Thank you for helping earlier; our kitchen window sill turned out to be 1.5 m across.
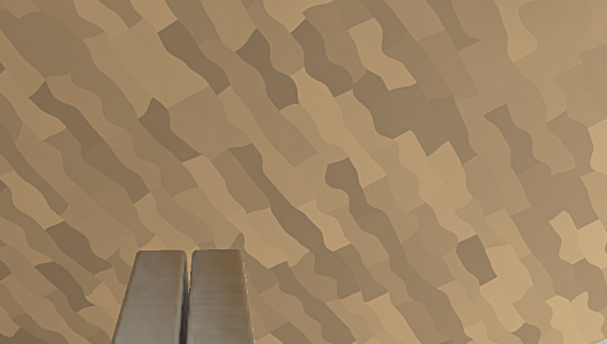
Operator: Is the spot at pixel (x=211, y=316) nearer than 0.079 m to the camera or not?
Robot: No.
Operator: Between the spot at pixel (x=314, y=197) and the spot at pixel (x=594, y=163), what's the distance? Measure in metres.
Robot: Approximately 0.198 m.
